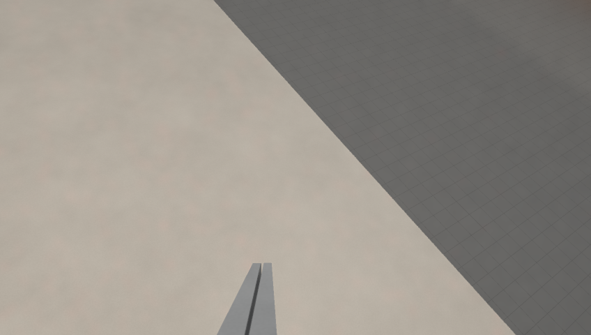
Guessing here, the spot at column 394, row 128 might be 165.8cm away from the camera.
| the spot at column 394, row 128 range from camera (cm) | 130.4 |
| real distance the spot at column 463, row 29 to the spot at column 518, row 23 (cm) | 32.6 |
